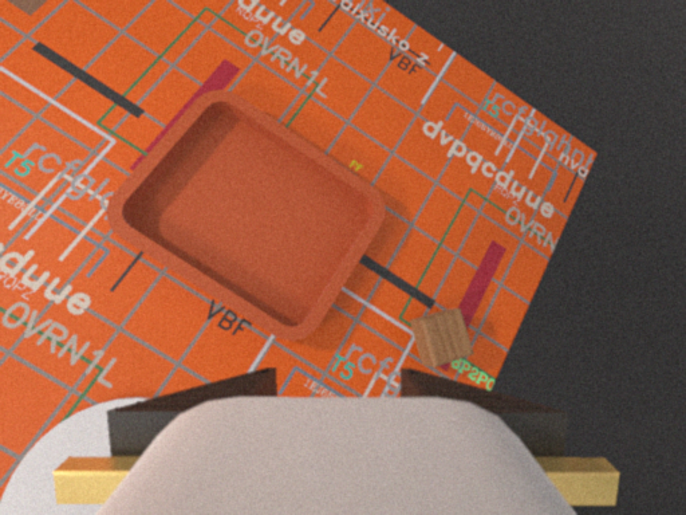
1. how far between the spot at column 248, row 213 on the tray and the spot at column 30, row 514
Approximately 174 mm.
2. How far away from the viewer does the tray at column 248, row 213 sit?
Approximately 214 mm.
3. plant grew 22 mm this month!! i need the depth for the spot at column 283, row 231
Approximately 216 mm.
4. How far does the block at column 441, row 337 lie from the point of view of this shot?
Approximately 205 mm.
